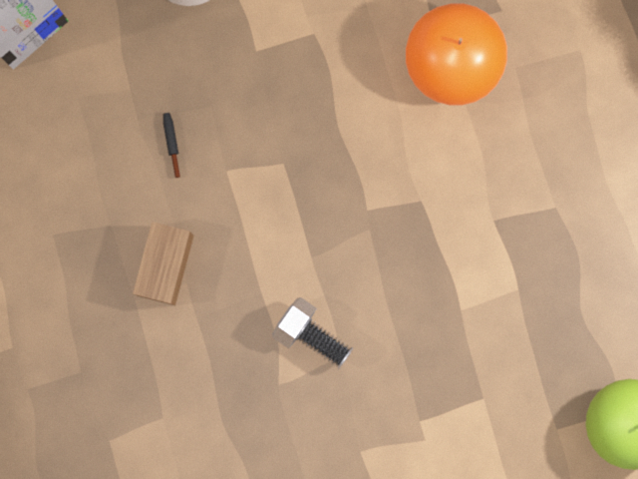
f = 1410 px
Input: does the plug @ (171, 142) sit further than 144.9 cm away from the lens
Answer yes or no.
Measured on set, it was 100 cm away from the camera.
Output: No
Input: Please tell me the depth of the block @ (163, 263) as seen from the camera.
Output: 97.2 cm
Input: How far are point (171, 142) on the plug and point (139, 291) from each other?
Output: 11.1 cm
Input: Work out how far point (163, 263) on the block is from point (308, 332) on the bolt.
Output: 11.1 cm
